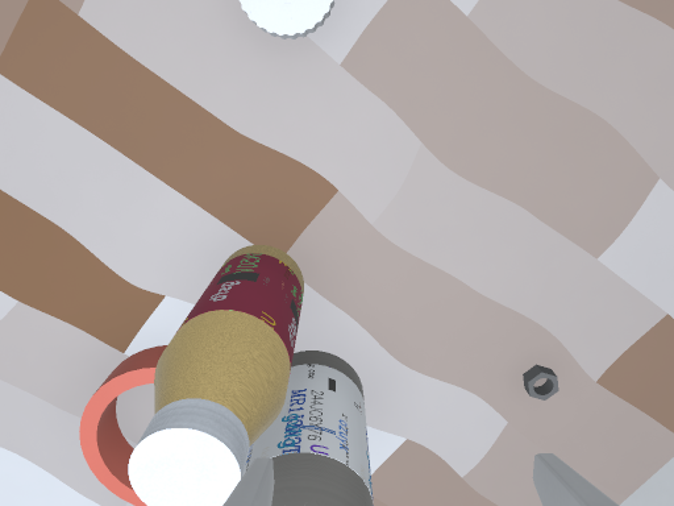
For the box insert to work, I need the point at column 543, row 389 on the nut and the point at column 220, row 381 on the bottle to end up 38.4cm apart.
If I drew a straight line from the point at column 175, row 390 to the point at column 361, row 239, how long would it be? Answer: 13.3cm
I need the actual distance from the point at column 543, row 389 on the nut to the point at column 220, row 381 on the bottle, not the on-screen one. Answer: 20.3cm
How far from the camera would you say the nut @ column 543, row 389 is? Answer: 27.7cm
